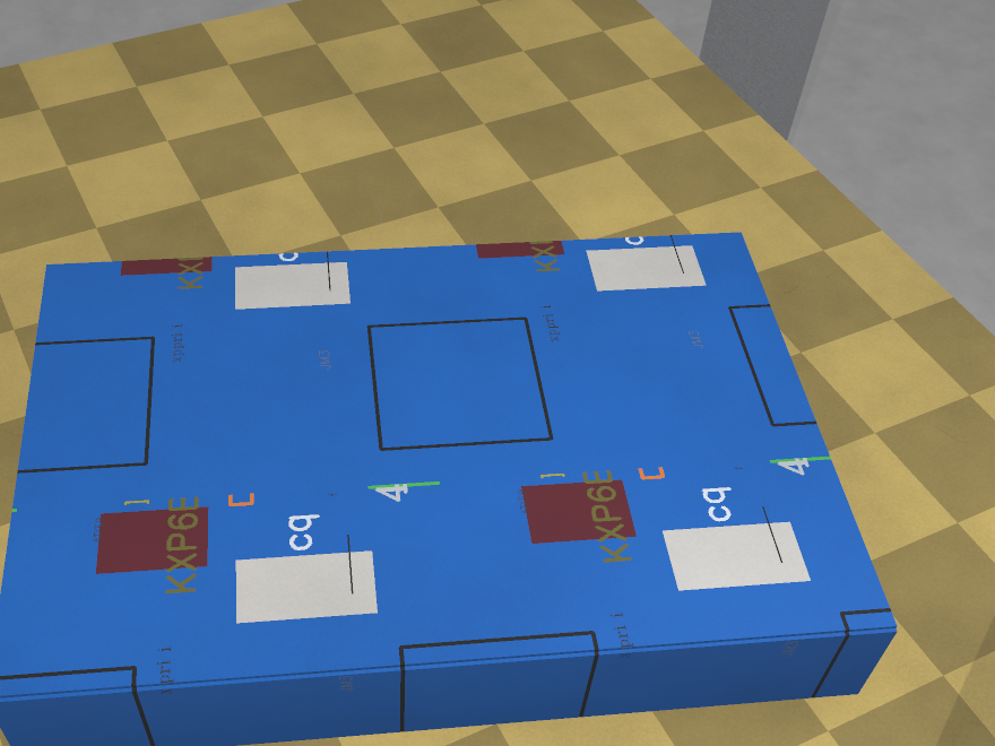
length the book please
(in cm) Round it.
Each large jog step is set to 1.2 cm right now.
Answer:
22 cm
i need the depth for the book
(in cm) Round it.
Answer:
32 cm
